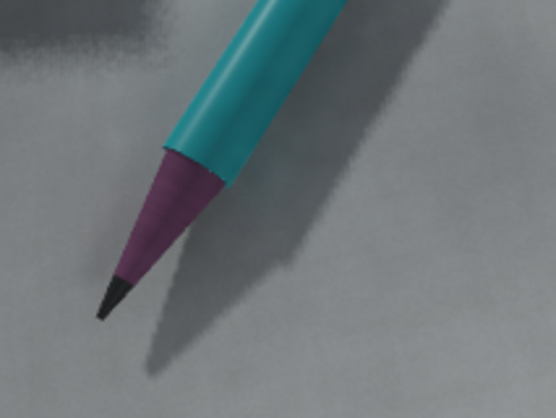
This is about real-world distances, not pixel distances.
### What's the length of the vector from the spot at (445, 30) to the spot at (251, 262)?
~53 millimetres

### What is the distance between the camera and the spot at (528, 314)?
~171 millimetres

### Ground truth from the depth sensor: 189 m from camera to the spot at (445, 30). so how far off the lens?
189 m can't be right. It looks like about 189 millimetres.

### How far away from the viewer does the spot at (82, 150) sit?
~201 millimetres

